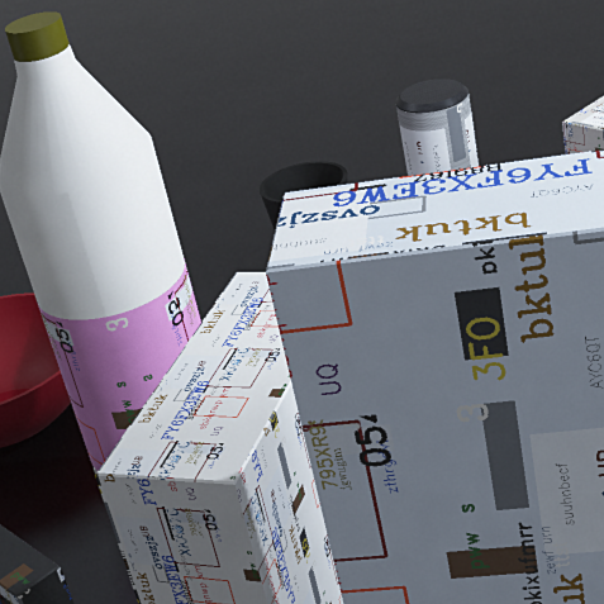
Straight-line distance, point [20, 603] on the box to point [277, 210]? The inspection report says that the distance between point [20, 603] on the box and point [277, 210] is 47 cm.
47 cm.

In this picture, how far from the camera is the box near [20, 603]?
Approximately 76.5 cm.

